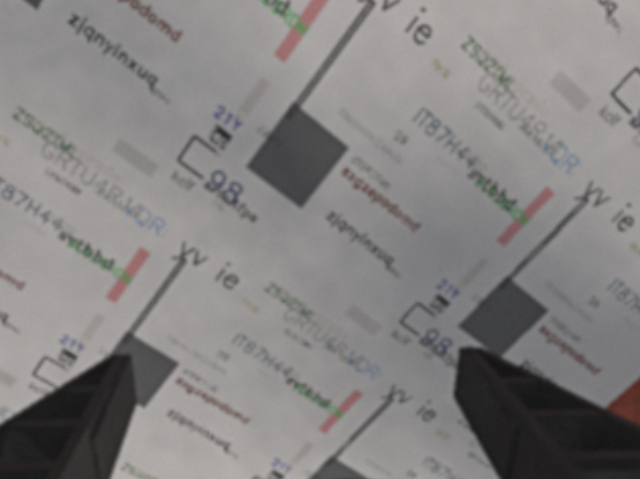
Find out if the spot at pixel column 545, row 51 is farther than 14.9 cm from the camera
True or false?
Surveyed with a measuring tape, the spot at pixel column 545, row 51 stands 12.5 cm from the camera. false
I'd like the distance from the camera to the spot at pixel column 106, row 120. 11.7 cm
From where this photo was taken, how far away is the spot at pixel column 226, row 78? 11.8 cm
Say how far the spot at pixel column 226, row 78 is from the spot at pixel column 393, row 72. 3.1 cm
